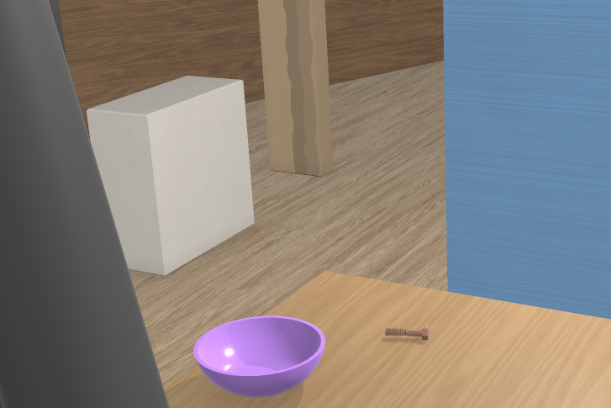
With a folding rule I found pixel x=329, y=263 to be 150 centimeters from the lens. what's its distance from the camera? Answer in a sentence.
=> Along the camera's viewing axis, pixel x=329, y=263 is 150 centimeters out.
